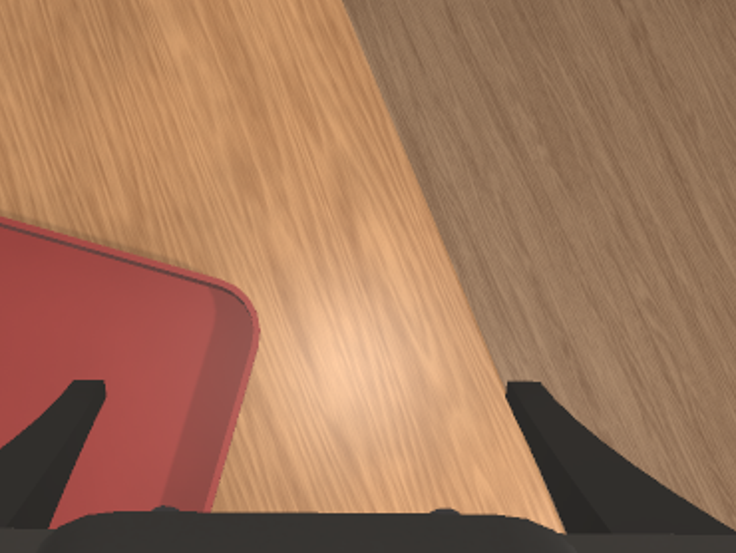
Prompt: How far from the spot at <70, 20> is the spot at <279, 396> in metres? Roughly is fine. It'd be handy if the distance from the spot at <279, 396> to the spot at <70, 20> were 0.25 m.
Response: 0.22 m

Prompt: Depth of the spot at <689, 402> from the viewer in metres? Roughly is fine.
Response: 1.22 m

